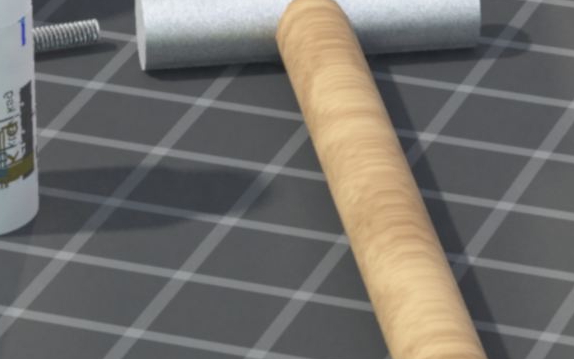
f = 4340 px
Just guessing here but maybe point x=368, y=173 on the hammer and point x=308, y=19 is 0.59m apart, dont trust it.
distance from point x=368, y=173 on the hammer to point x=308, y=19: 0.11m.
